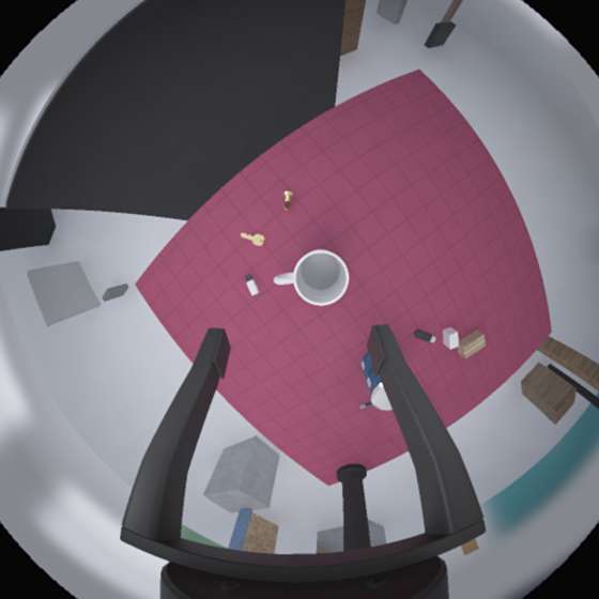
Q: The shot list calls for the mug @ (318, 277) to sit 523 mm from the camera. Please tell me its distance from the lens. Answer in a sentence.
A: The camera depth at the mug @ (318, 277) is 417 mm.
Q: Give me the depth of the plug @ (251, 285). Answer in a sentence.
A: The camera depth at the plug @ (251, 285) is 424 mm.
